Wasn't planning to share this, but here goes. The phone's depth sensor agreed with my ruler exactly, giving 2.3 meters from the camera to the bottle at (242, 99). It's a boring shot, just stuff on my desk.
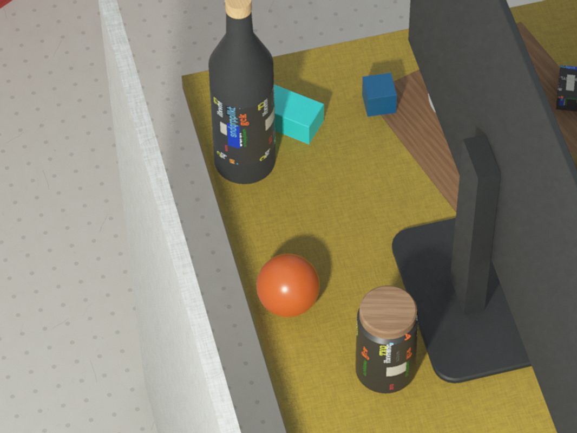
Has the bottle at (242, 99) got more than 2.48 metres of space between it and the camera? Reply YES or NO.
NO
